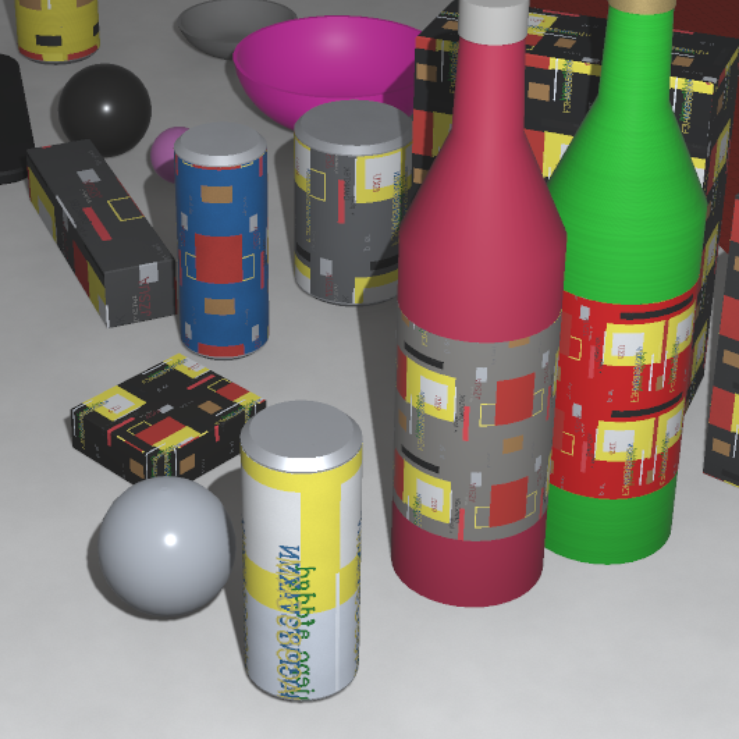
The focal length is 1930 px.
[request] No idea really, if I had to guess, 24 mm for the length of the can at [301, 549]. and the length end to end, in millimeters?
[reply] 139
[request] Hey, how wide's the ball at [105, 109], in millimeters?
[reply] 64
